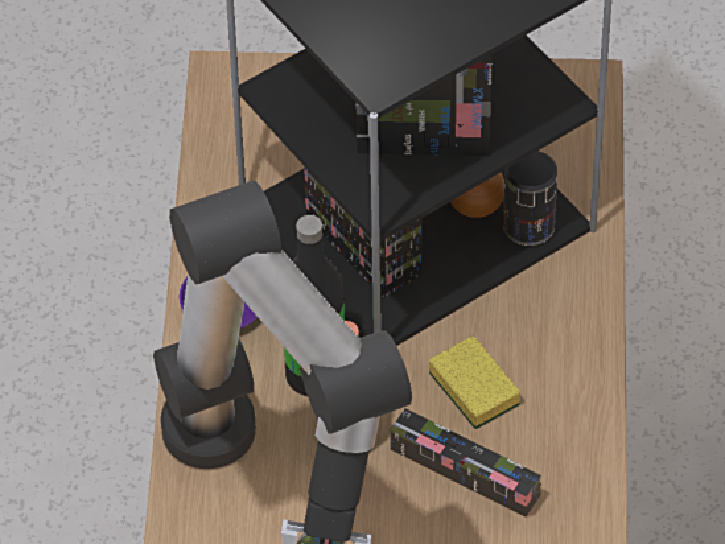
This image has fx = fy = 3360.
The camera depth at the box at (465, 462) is 4.06 m.
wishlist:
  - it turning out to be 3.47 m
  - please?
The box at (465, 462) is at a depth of 4.06 m.
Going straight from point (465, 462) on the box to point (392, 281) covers 0.3 m.
